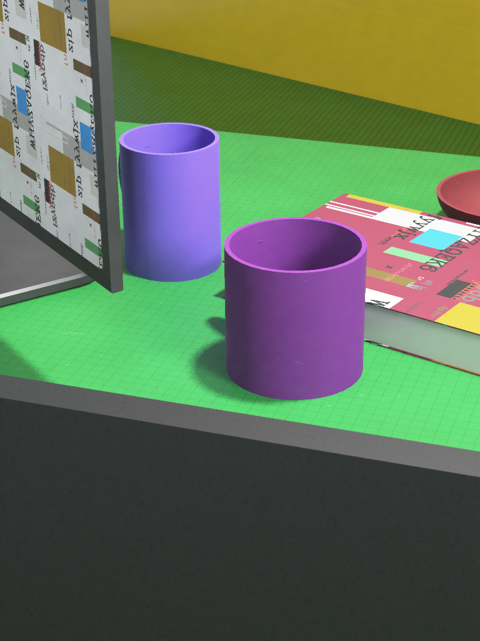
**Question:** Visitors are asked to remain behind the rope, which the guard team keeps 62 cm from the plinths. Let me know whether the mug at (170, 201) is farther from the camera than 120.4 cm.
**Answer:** No

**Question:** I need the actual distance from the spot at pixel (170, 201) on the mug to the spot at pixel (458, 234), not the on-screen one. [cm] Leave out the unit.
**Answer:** 21.1

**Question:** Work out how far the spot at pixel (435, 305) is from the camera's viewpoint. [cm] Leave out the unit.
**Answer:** 90.5

